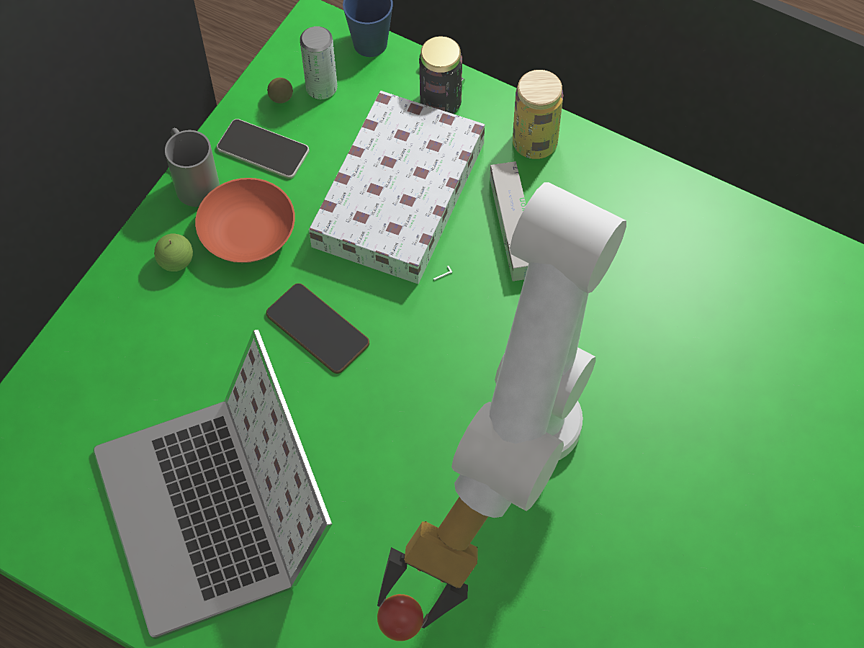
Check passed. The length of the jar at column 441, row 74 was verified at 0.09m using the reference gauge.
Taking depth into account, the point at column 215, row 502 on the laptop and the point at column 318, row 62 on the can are 0.54m apart.
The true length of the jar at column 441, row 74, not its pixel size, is 0.09m.
